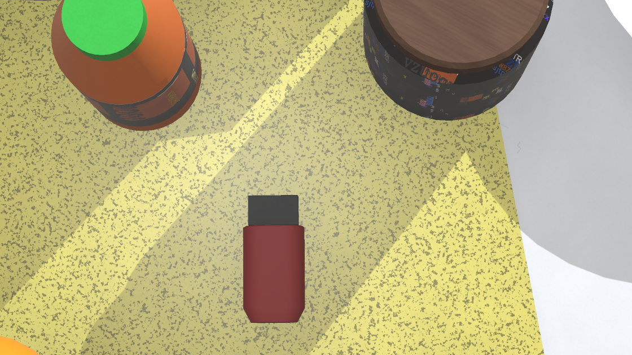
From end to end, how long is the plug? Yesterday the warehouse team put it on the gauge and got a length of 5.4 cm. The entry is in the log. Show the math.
Physical size: about 5.4 cm (given)
There's nothing to calculate: the length is 5.4 cm.
